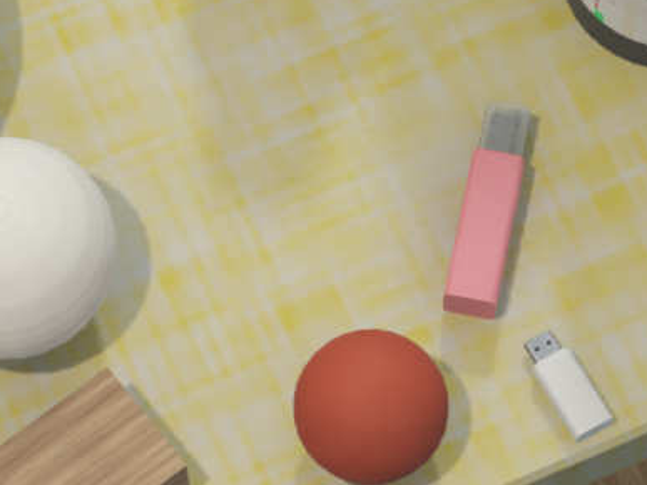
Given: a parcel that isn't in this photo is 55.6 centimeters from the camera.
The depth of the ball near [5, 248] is 90.7 centimeters.
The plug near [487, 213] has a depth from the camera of 95.3 centimeters.
